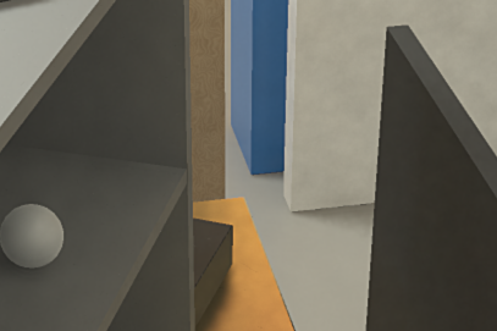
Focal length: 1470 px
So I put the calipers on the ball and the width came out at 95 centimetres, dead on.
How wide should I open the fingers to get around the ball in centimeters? About 3.8 centimetres, going by the photo. Is 95 centimetres a typo?
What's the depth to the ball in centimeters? 90 centimetres.
